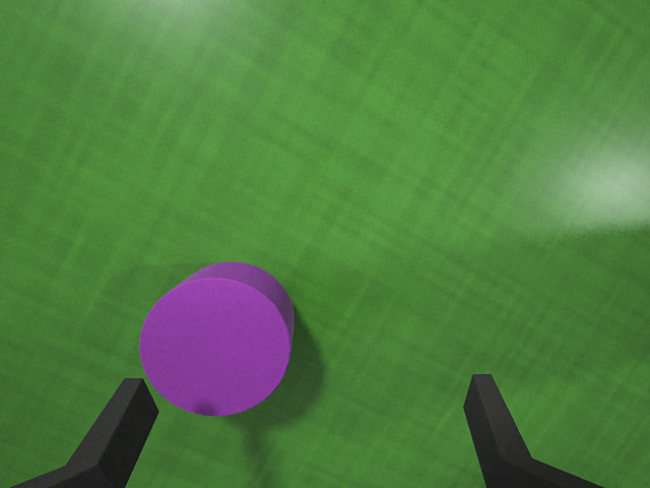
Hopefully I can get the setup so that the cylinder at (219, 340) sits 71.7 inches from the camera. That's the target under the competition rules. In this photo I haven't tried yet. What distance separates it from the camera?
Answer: roughly 4.9 inches
